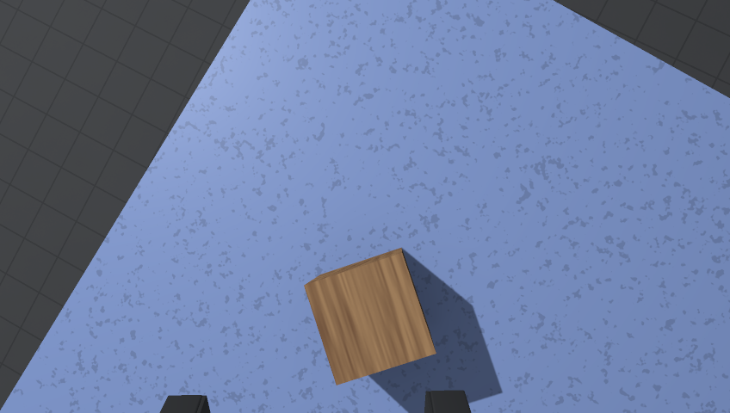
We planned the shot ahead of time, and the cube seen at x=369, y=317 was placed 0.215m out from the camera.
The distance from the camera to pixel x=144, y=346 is 0.27m.
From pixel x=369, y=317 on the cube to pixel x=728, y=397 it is 0.193m.
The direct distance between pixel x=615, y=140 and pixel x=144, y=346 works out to 0.28m.
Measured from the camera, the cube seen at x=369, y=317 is 0.215m away.
